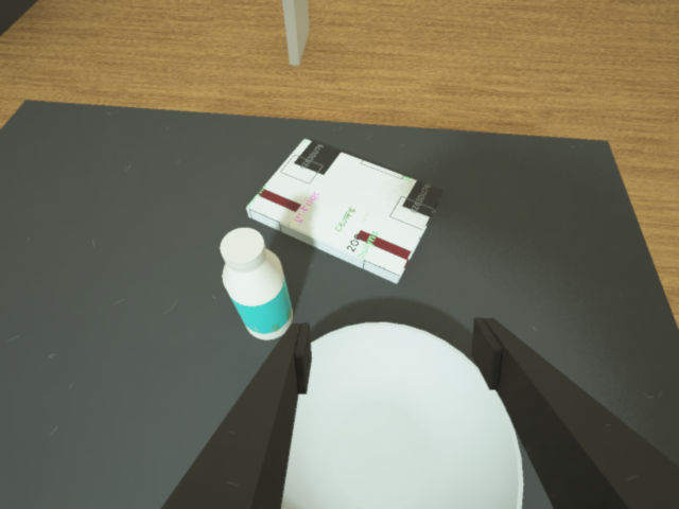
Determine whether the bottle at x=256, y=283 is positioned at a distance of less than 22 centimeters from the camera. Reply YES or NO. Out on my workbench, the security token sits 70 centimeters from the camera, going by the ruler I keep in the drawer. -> NO
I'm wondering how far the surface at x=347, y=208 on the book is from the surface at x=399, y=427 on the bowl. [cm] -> 22 centimeters
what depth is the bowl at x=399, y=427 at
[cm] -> 32 centimeters
